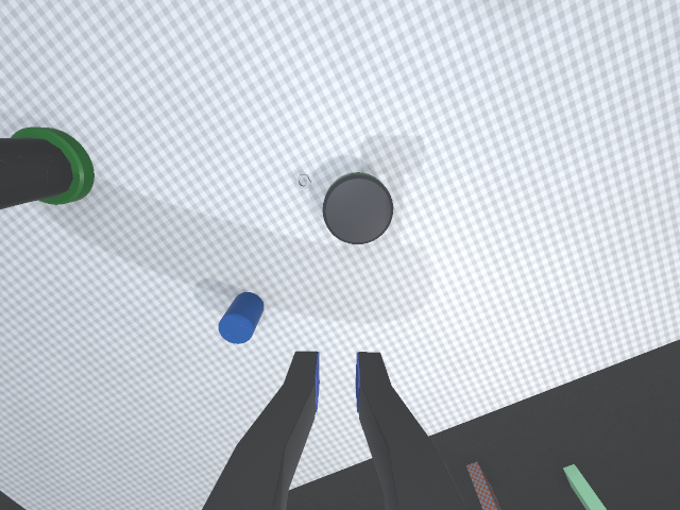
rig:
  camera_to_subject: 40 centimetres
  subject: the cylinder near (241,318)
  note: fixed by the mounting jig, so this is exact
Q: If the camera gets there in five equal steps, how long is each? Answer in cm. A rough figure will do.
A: 8 centimetres
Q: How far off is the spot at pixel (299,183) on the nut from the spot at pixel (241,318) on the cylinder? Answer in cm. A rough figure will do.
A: 18 centimetres
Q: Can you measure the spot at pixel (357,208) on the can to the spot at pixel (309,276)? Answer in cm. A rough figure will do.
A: 13 centimetres
